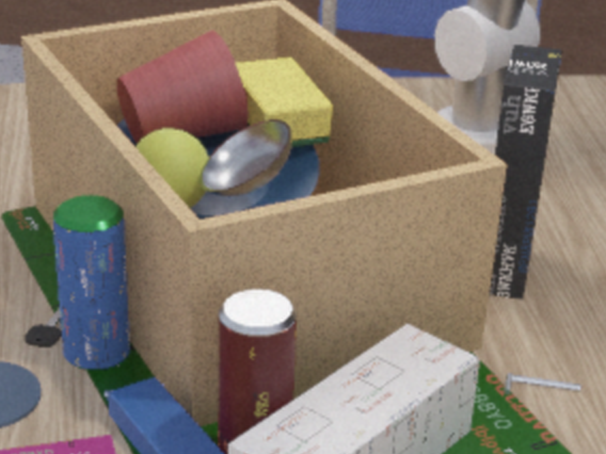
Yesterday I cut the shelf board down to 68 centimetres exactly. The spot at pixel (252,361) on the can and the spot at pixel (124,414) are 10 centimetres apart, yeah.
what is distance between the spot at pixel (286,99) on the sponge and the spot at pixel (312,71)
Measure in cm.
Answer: 5.9 centimetres
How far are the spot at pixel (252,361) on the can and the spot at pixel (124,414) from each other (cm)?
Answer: 10 centimetres
